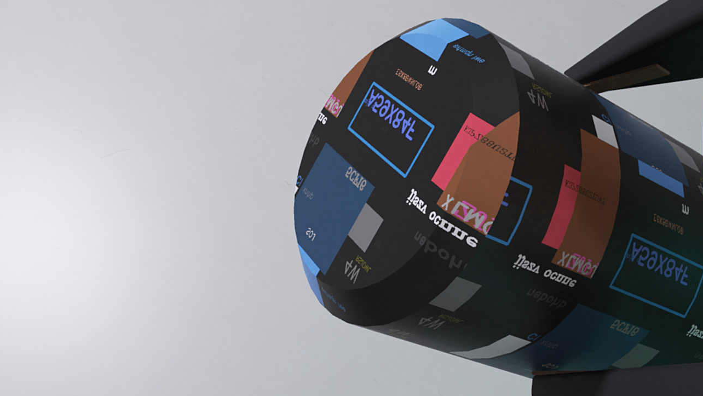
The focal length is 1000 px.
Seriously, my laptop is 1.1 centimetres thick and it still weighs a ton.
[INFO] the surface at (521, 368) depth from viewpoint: 21.9 centimetres.
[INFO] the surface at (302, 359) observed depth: 100.1 centimetres.
